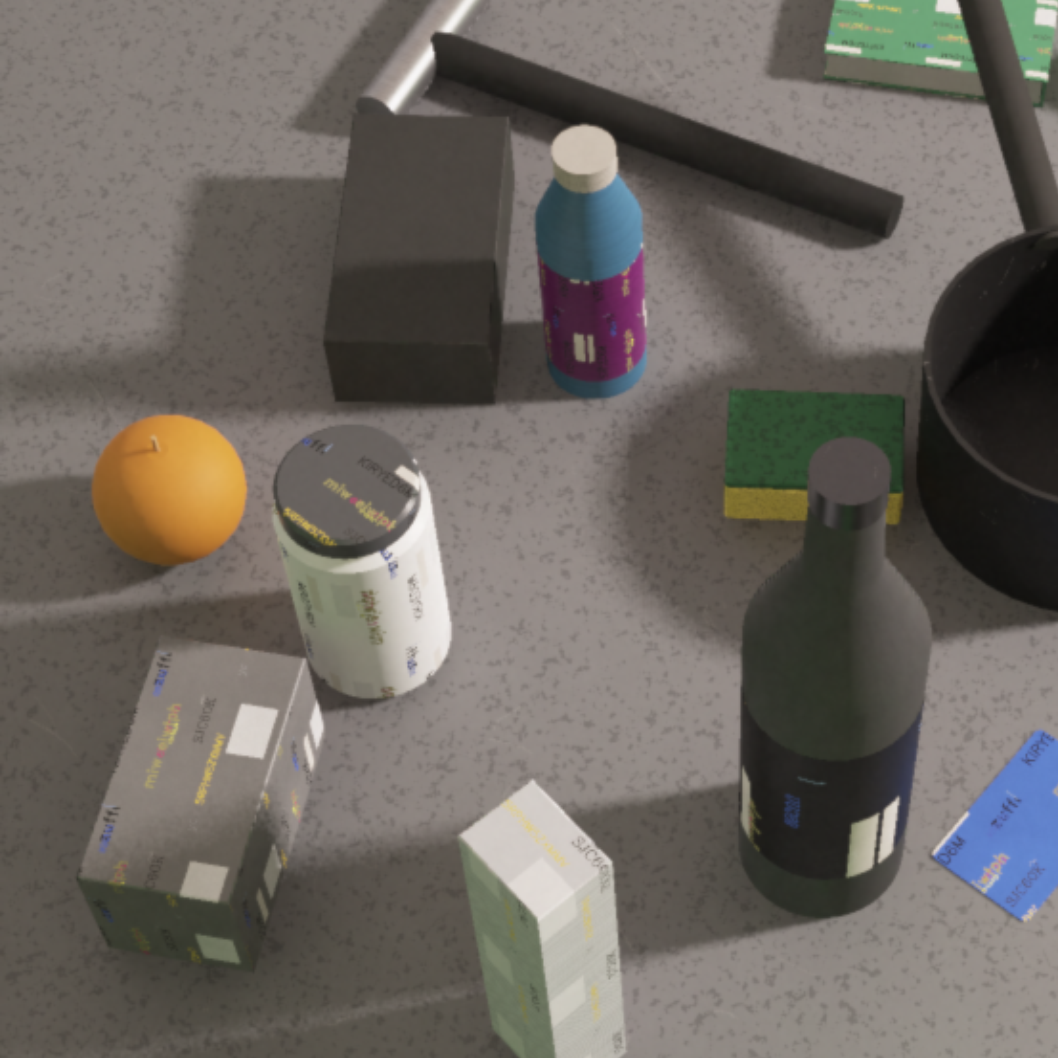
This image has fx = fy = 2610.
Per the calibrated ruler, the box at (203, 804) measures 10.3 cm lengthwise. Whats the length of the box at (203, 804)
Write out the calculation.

True size = 10.3 cm (your figure)
So the length is 10.3 cm.
